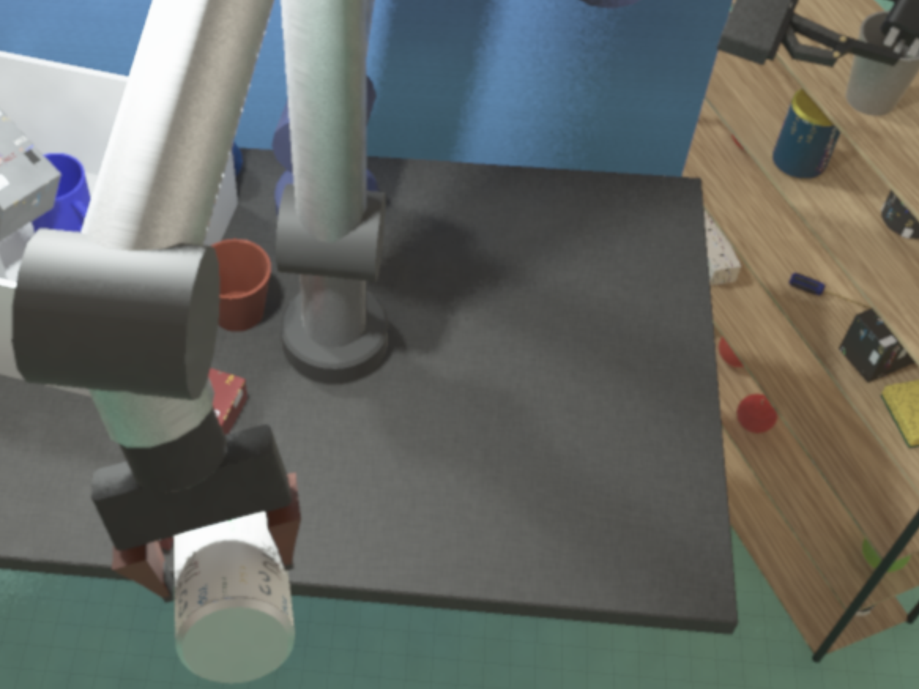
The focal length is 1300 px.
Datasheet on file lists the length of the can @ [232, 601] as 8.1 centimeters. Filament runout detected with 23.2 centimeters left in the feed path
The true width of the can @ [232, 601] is 5.7 centimeters.
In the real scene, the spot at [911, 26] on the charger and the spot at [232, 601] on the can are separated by 63.1 centimeters, point to point.
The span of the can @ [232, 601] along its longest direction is 8.1 centimeters.
